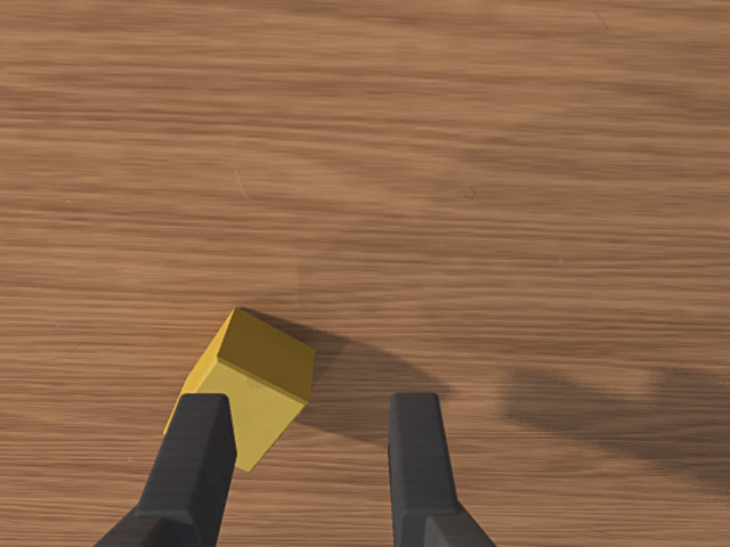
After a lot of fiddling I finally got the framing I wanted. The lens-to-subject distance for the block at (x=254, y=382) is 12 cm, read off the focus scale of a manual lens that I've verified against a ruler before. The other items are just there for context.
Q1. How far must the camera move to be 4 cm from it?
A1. That comes to 8 cm.

